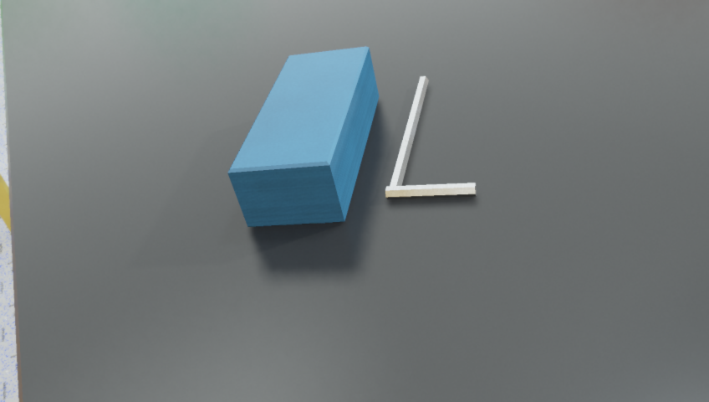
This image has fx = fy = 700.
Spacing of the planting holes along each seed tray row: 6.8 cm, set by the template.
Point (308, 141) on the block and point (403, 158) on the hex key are 3.7 cm apart.
